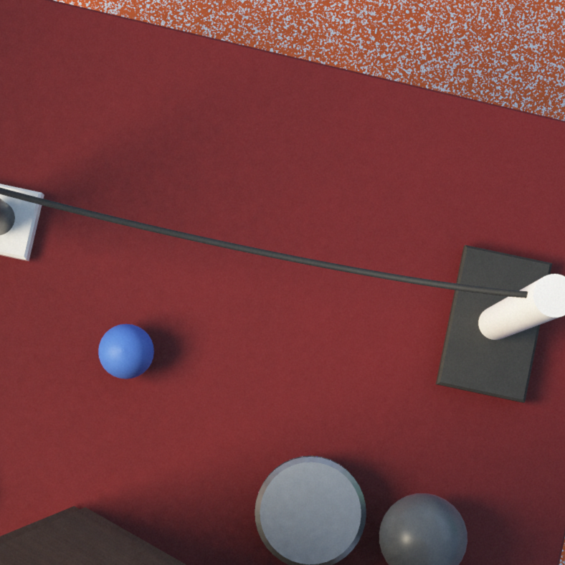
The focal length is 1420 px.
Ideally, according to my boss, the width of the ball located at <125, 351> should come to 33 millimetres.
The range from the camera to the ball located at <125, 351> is 1082 millimetres.
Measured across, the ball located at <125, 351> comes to 42 millimetres.
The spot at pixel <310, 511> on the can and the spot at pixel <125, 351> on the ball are 186 millimetres apart.
